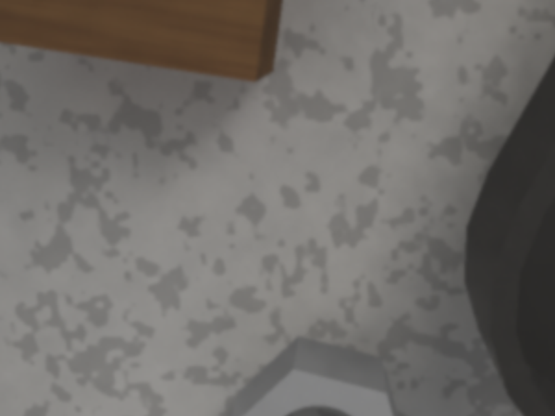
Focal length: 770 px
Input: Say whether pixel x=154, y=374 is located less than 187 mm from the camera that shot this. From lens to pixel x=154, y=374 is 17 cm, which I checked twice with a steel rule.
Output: yes
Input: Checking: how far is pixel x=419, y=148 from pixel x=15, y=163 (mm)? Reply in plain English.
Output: In the real scene, pixel x=419, y=148 and pixel x=15, y=163 are separated by 83 mm, point to point.
